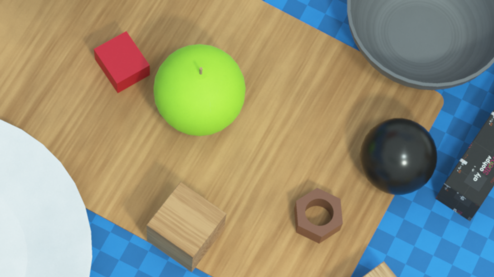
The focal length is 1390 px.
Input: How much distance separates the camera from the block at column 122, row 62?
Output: 121.5 centimetres.
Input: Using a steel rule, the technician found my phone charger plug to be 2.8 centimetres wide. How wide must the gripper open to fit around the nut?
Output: 4.4 centimetres.
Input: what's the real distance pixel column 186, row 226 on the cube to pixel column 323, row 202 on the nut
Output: 12.8 centimetres.
